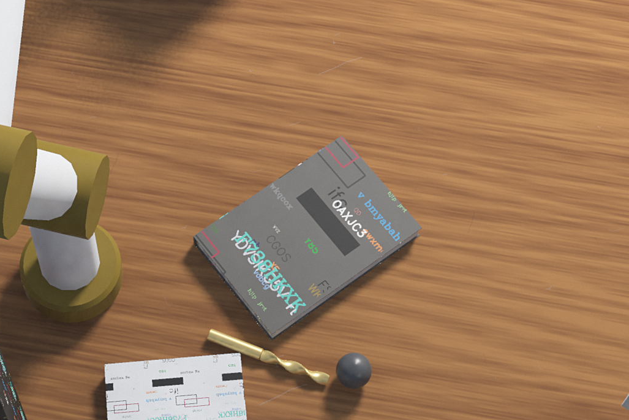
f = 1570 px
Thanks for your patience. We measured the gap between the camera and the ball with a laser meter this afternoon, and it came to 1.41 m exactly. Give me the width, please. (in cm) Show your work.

Depth = 141.0 cm (given)
Edges: (335, 370), (371, 370)
Span in the image = 371 − 335 = 36 px
Actual span = depth × span in the image ÷ focal length = 141.0 × 36 ÷ 1570 = 3.2 cm
